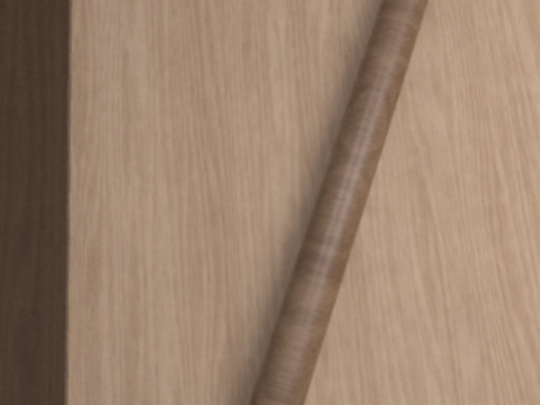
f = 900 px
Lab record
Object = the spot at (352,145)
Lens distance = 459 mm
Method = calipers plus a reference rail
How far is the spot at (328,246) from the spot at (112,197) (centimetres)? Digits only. 12.1
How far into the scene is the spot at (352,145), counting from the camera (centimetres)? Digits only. 45.9
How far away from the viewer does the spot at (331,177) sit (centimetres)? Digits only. 45.5
